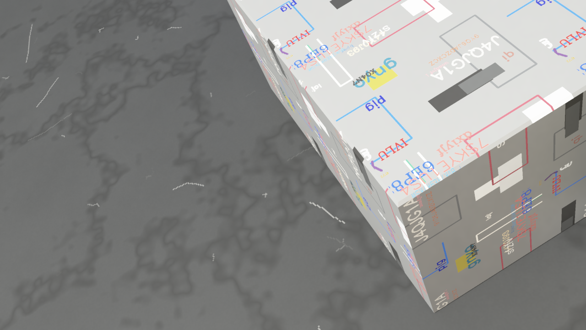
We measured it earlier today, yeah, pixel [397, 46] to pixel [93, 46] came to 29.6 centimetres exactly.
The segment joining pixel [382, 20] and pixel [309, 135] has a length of 9.1 centimetres.
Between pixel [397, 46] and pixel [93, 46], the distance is 29.6 centimetres.
